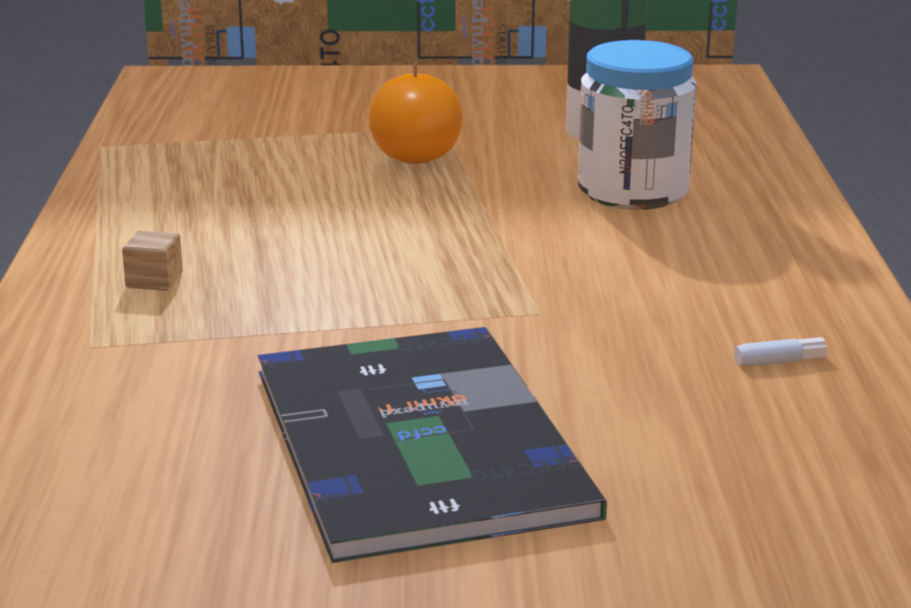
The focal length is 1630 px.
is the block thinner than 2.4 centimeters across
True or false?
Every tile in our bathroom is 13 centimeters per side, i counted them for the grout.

false

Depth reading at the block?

roughly 102.4 centimeters

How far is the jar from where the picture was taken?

roughly 112.7 centimeters

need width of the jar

roughly 7.9 centimeters

